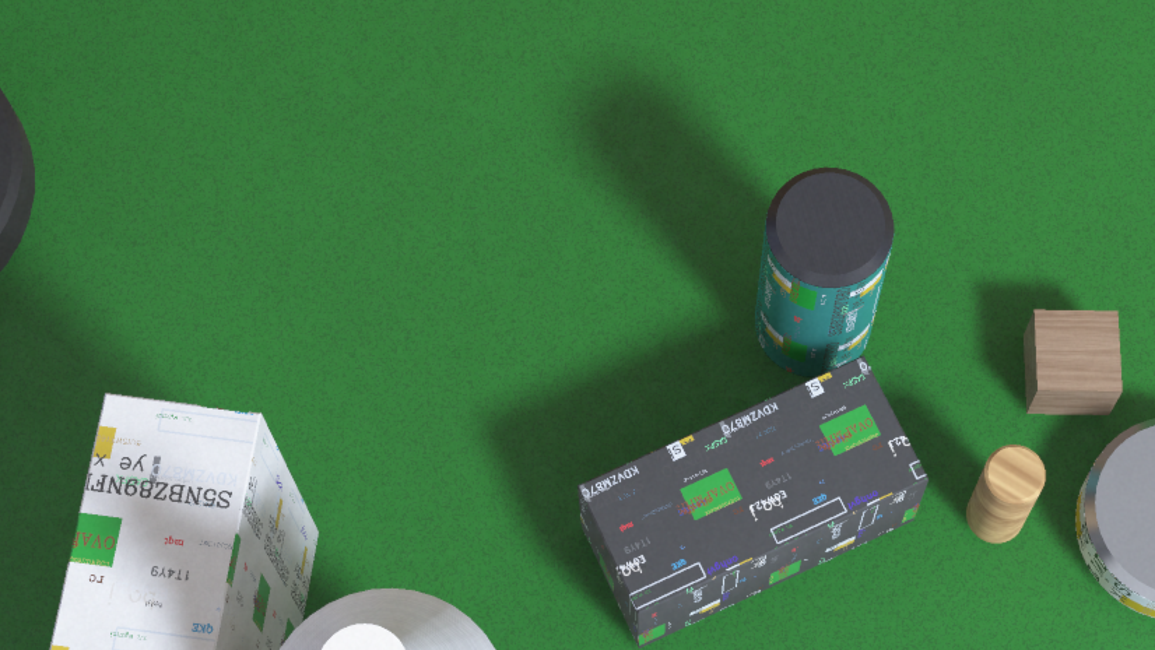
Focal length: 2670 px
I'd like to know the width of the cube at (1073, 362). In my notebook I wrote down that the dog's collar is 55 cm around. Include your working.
Depth ≈ 117.7 cm
Endpoints: (1025, 362), (1120, 362)
Apparent size = 1120 − 1025 = 95 px
Real size = depth × apparent size ÷ focal length = 117.7 × 95 ÷ 2670 = 4.2 cm
